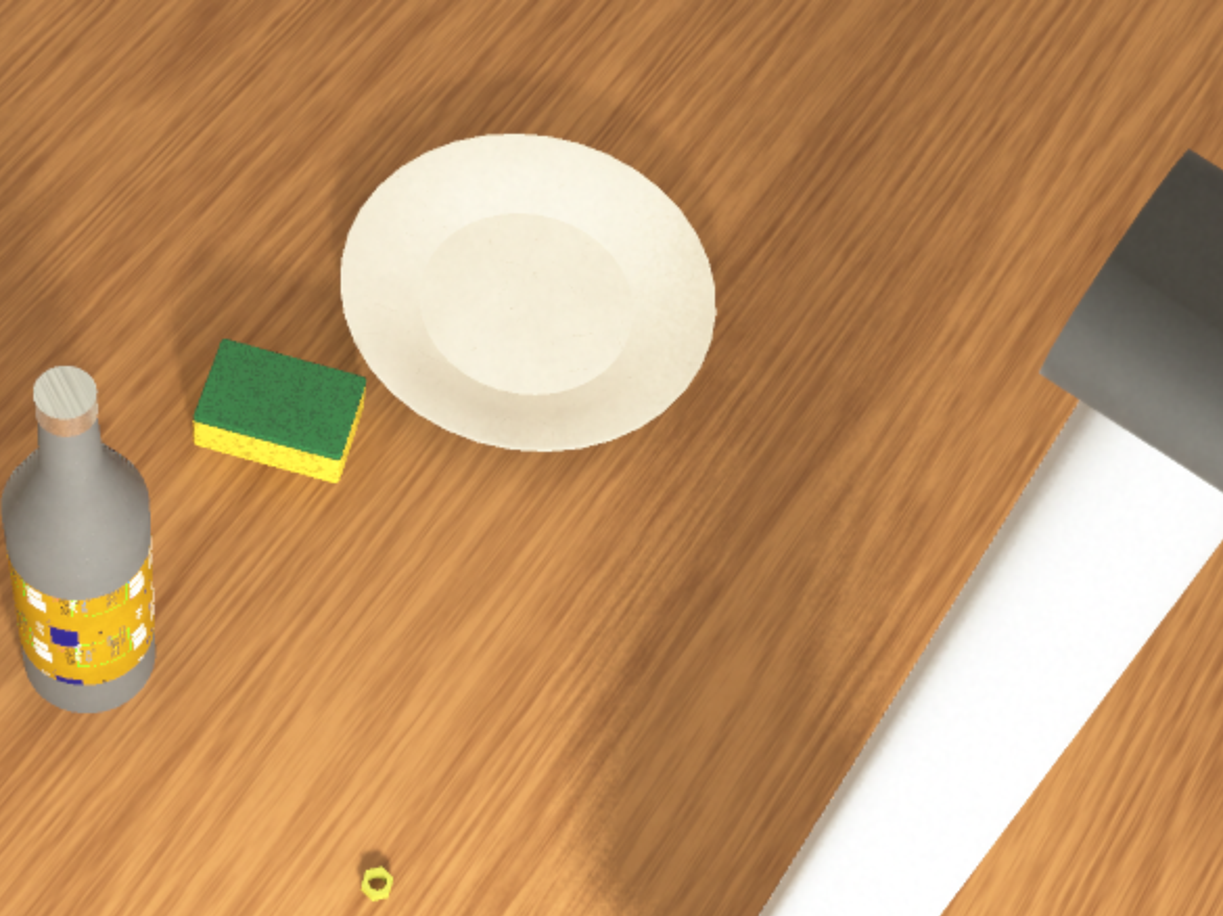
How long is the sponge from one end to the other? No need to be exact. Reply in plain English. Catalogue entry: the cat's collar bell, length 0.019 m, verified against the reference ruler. 0.1 m, roughly.
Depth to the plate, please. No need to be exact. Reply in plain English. Close to 1.6 m.
